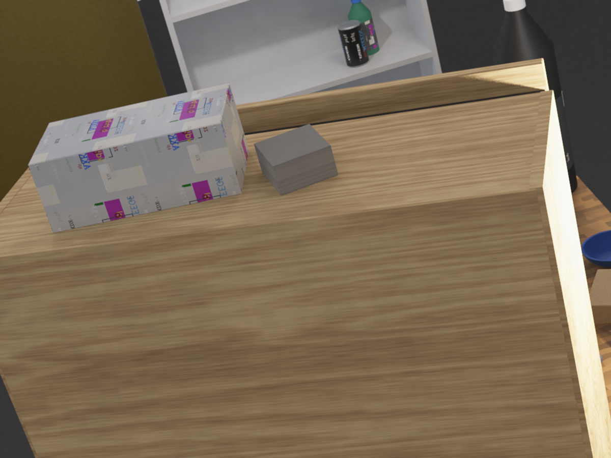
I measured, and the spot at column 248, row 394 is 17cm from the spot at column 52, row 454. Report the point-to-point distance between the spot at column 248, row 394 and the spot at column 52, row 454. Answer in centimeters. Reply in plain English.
The Euclidean distance from the spot at column 248, row 394 to the spot at column 52, row 454 measures 17 centimeters.
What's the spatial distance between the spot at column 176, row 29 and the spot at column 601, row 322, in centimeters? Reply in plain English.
The vector from the spot at column 176, row 29 to the spot at column 601, row 322 has a length of 196.1 centimeters.
